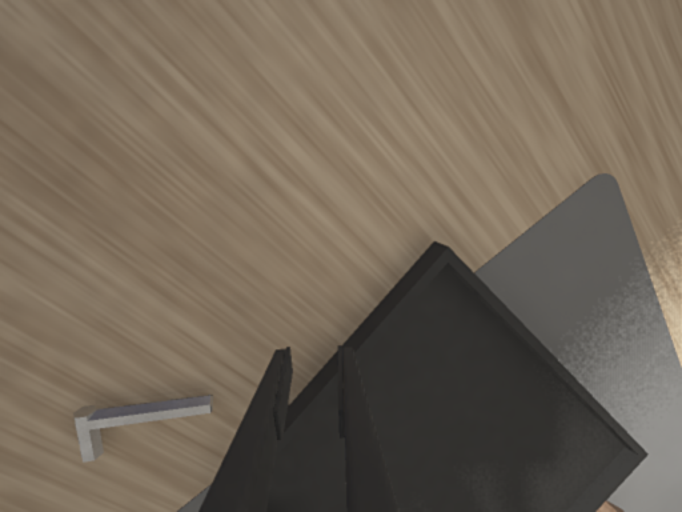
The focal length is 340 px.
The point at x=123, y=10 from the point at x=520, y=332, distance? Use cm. 18.4
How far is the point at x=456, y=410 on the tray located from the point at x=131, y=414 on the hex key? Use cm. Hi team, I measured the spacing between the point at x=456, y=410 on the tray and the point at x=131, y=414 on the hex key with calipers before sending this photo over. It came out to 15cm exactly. 15
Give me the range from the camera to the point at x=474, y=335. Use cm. 16.8
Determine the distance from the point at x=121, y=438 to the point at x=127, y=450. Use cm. 0.6
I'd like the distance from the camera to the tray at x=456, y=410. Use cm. 17.7
